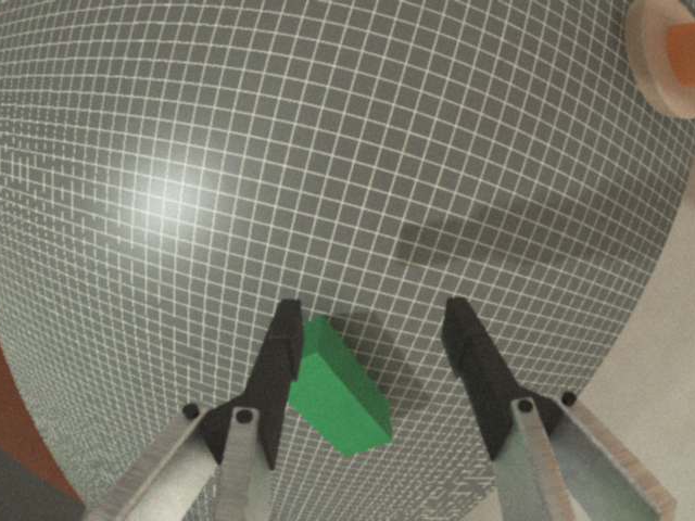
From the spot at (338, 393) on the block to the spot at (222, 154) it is 149 millimeters.
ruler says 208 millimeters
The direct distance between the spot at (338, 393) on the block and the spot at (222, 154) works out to 208 millimeters.
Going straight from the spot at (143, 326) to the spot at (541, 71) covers 433 millimeters.
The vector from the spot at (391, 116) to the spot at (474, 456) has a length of 415 millimeters.
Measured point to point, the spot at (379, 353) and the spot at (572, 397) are 212 millimeters apart.
